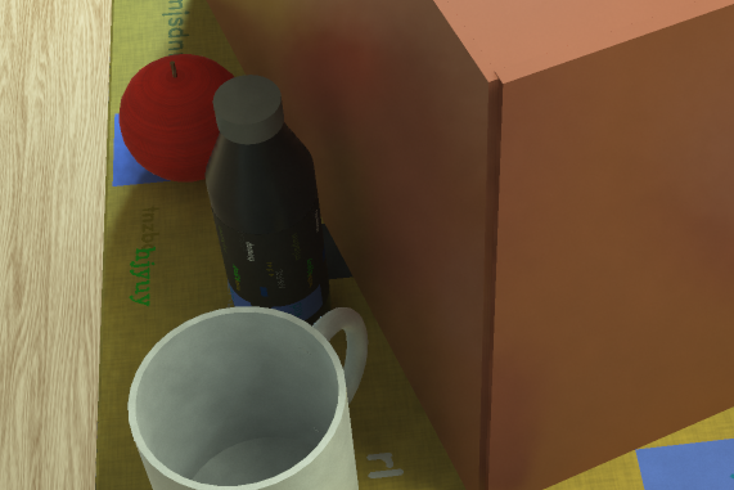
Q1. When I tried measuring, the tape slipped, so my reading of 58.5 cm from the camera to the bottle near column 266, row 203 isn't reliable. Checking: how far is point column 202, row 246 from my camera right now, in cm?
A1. 76.7 cm

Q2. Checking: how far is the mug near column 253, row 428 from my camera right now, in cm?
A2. 67.9 cm

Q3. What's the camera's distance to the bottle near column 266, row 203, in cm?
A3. 63.5 cm

